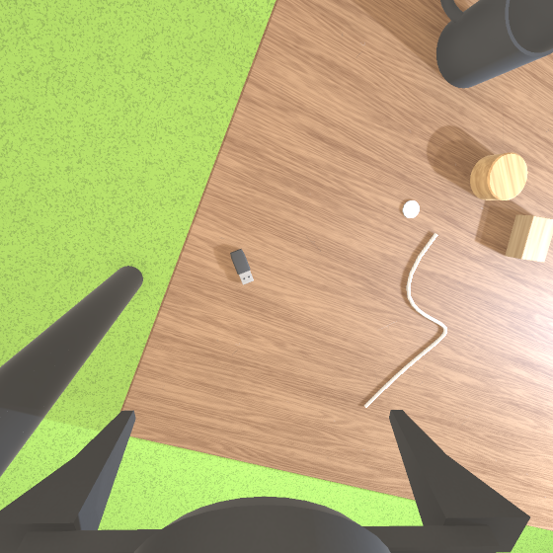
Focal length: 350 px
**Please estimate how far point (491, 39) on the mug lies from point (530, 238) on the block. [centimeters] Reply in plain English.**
Between point (491, 39) on the mug and point (530, 238) on the block, the distance is 21.3 cm.

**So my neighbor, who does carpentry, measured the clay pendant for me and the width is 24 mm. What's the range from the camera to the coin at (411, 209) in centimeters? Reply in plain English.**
The distance between the lens and the coin at (411, 209) is 38.1 cm.

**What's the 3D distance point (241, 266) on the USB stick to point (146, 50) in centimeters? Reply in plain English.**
The distance from point (241, 266) on the USB stick to point (146, 50) is 102.9 cm.

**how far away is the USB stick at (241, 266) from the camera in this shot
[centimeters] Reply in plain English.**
The USB stick at (241, 266) sits 35.3 cm from the camera.

